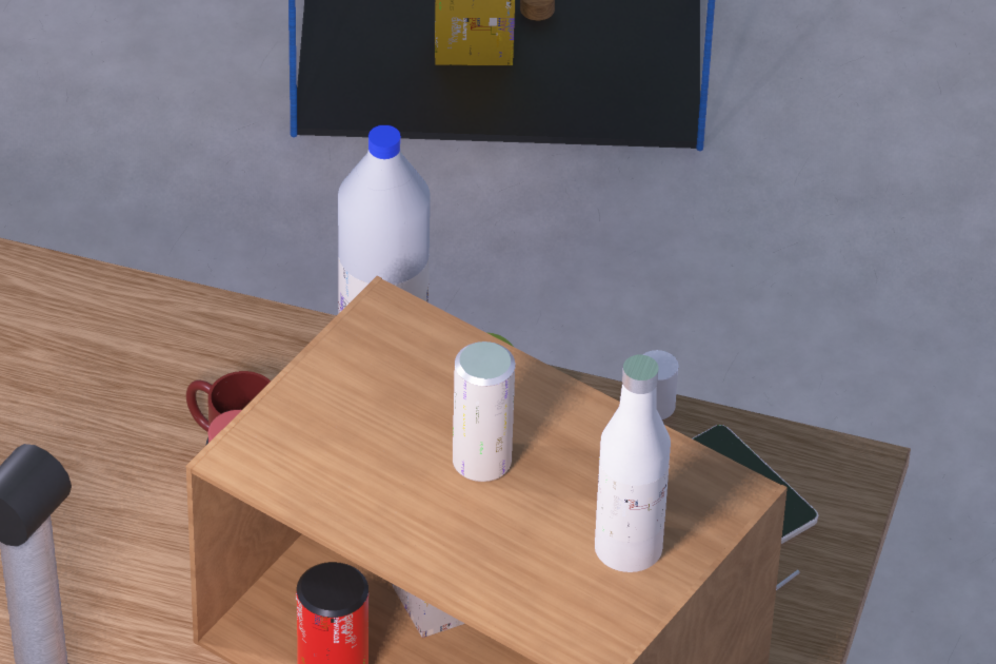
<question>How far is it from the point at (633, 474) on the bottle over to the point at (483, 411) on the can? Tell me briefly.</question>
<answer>They're about 0.17 m apart.</answer>
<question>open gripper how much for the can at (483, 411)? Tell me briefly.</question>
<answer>roughly 0.05 m</answer>
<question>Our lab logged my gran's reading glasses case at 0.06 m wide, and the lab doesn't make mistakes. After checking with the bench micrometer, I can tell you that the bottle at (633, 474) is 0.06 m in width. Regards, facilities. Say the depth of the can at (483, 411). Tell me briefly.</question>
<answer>Depth: 4.09 m.</answer>
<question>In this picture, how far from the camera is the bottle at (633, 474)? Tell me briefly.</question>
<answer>The camera is 3.99 m from the bottle at (633, 474).</answer>
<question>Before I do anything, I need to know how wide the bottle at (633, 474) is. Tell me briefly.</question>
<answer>0.06 m wide.</answer>
